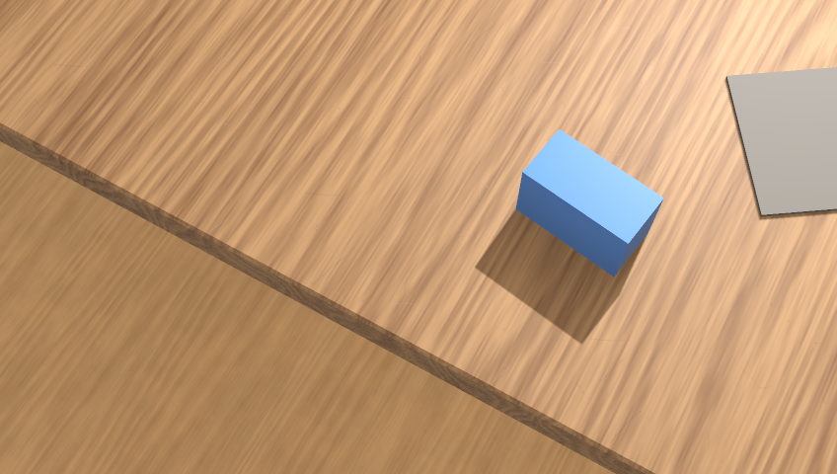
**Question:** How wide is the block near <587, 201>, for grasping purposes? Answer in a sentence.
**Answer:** Measured across, the block near <587, 201> comes to 6.8 cm.

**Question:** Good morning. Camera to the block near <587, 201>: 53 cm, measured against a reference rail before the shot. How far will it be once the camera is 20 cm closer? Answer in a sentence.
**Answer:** Going by the figure you gave, it's 33 cm.

